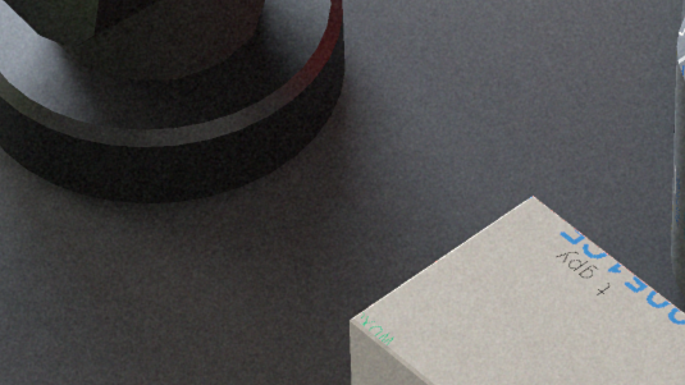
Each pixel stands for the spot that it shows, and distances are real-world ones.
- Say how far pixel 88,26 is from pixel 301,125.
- 10 cm
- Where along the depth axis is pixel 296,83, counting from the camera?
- 174 cm
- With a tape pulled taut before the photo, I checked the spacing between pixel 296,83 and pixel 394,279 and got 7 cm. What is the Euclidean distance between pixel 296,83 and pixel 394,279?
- 7 cm
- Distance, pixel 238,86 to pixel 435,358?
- 43 cm
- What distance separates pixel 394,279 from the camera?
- 163 cm
